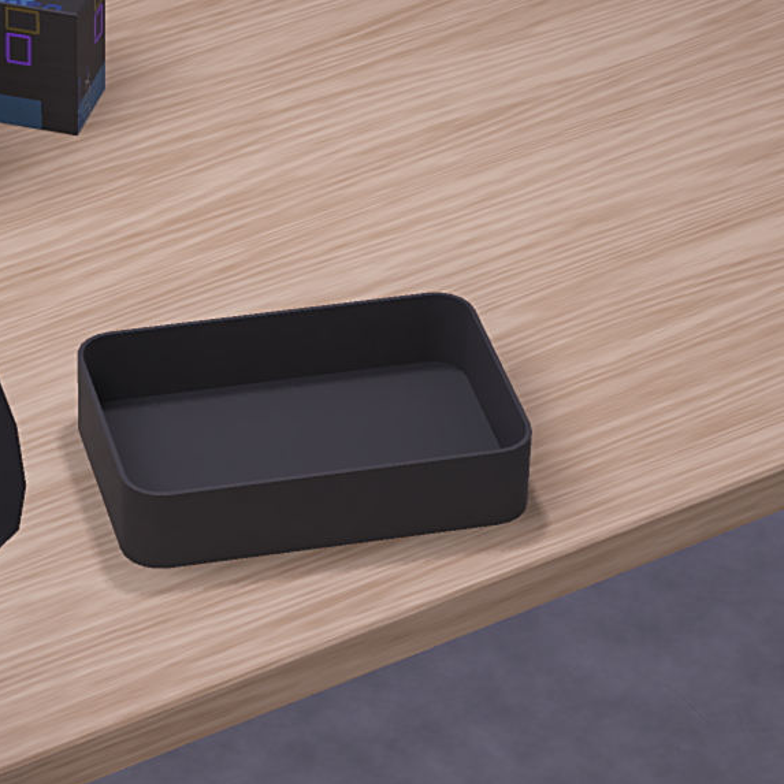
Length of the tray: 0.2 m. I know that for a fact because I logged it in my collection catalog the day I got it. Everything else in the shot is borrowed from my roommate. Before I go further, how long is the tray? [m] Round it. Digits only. 0.2
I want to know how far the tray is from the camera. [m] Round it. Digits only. 2.2
